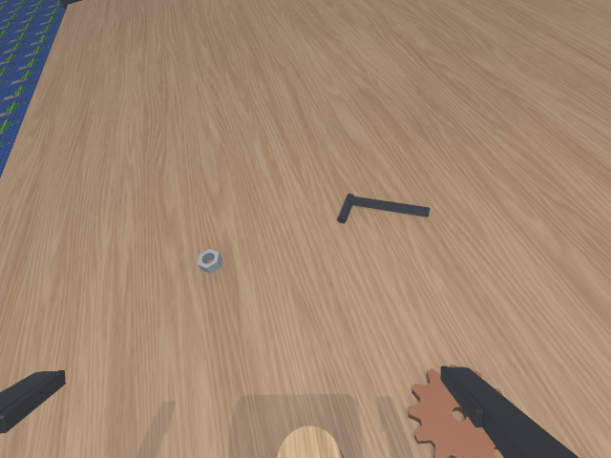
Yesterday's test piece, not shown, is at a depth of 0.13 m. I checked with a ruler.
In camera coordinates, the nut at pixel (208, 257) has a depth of 0.304 m.
